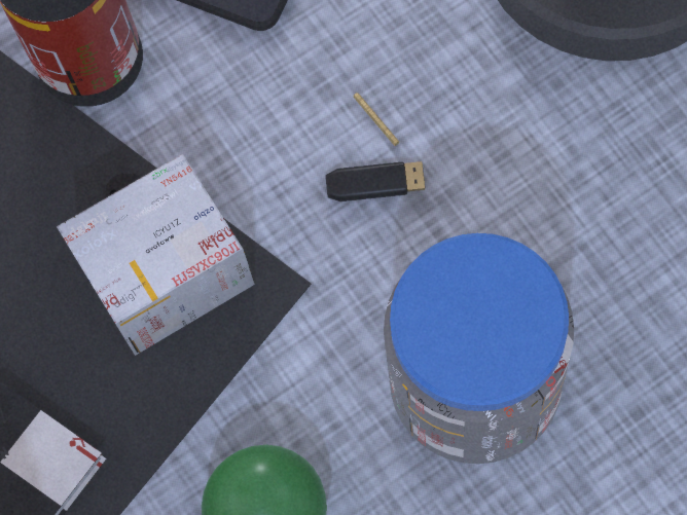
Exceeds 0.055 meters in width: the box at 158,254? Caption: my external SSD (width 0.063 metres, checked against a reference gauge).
yes
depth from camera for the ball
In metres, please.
0.863 meters
